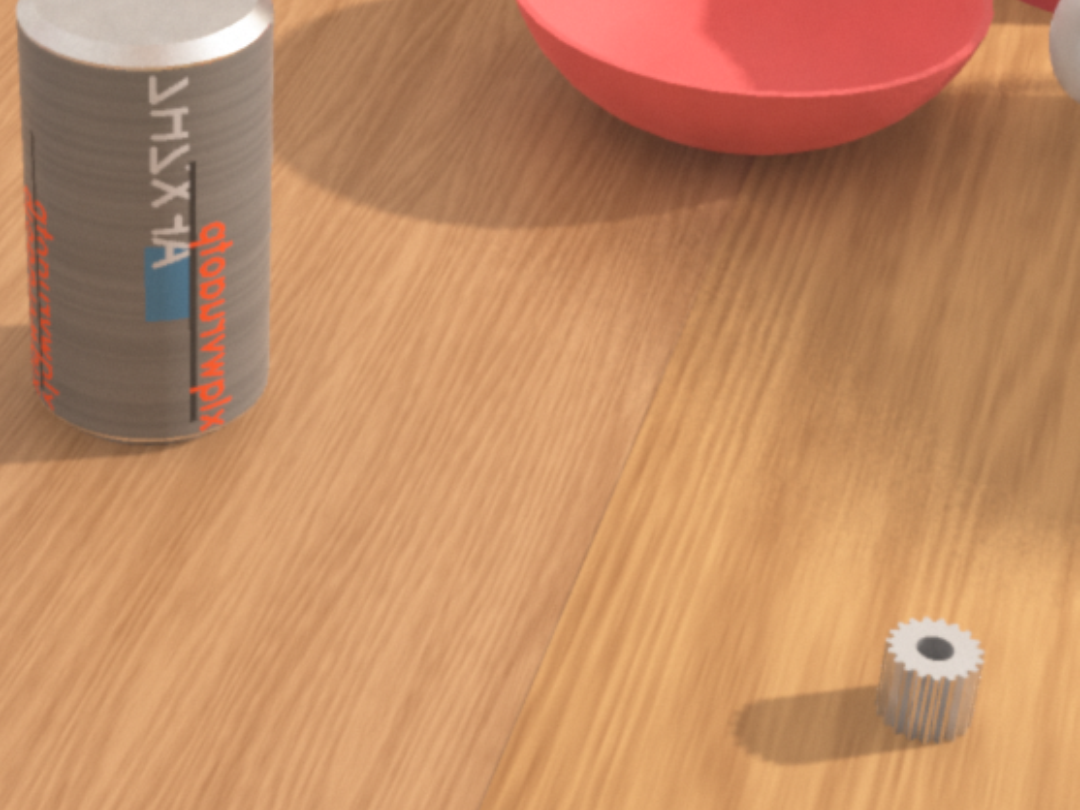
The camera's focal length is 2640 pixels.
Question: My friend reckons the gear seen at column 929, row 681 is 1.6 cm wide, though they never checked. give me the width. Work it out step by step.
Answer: Distance from the camera ~ 62.1 cm
Edges: (880, 670), (975, 689)
Size in the image = sqrt((975 - 880)**2 + (689 - 670)**2) = 97 px
Actual size = distance from the camera * size in the image / focal length = 62.1 * 97 / 2640 = 2.3 cm
